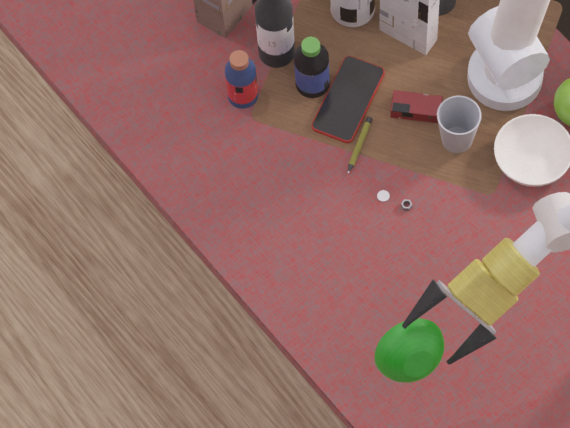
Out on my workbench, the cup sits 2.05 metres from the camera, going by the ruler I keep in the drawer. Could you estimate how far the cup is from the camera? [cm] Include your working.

Distance from the camera ~ 205.0 cm, as given
So the depth is 205.0 cm.
